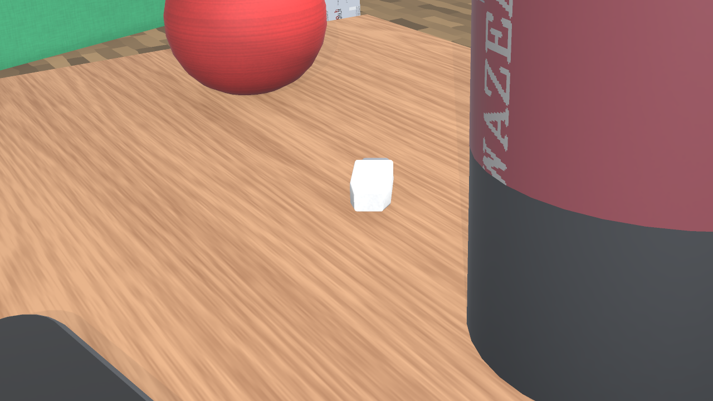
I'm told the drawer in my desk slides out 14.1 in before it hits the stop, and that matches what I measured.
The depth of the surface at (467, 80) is 13.8 in.
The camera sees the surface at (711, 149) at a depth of 5.2 in.
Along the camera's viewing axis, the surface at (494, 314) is 6.7 in out.
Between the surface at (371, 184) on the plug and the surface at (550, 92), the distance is 4.1 in.
